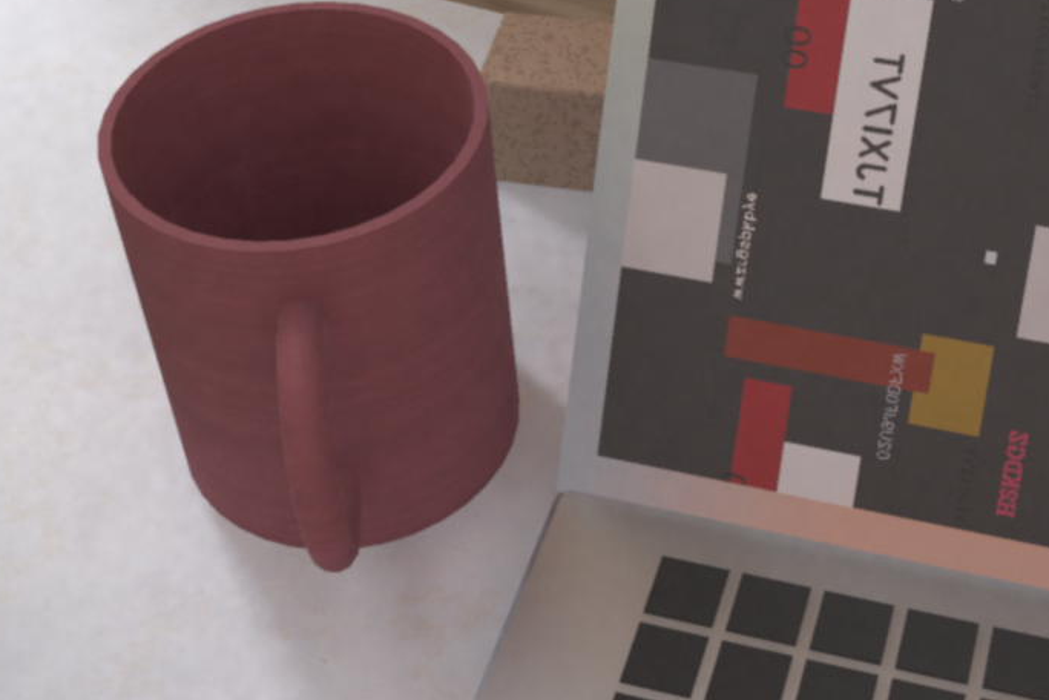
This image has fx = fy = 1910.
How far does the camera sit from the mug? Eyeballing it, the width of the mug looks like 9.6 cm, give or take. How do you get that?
Real size ≈ 8.3 cm
Endpoints: (149, 334), (500, 230)
Size in the image = √((500 - 149)² + (334 - 230)²) = 366 px
Distance = focal length × real size / size in the image = 1910 × 8.3 / 366 = 43.3 cm
